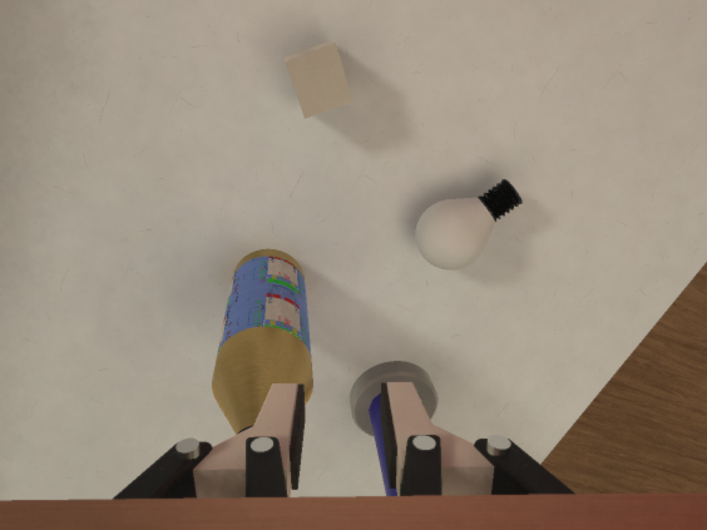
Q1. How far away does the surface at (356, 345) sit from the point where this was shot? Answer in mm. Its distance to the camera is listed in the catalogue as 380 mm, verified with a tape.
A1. 380 mm.

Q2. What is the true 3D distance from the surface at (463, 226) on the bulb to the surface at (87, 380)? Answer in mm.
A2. Approximately 295 mm.

